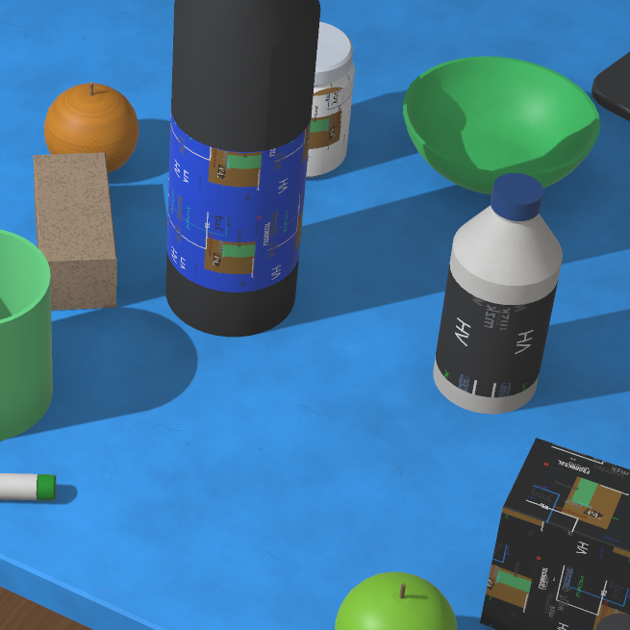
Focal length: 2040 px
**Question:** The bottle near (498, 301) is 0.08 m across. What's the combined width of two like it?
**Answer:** 0.16 m

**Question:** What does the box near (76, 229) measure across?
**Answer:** 0.06 m

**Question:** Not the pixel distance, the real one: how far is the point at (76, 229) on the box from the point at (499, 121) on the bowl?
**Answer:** 0.44 m

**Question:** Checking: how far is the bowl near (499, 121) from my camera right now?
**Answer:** 1.86 m

